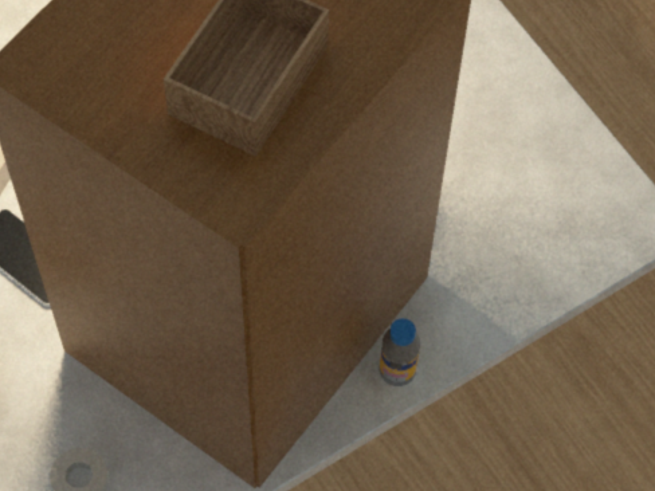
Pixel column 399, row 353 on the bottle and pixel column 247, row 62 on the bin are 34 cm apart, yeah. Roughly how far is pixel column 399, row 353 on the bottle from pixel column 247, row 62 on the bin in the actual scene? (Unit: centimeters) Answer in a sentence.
The answer is 34 cm.
